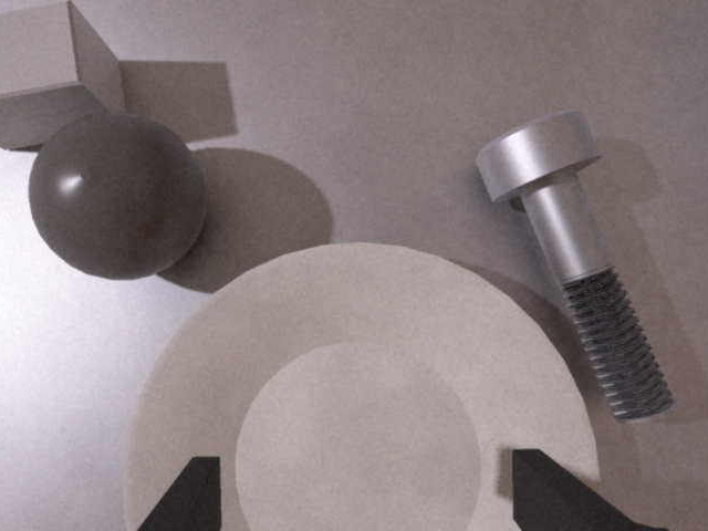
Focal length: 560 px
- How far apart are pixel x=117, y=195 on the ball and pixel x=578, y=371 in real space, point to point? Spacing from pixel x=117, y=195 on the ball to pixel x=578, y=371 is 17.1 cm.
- 17.1 cm
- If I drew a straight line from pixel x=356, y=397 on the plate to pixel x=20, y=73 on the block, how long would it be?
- 15.6 cm
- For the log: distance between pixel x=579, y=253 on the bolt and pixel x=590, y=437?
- 6.1 cm
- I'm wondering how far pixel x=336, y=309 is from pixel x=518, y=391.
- 6.9 cm
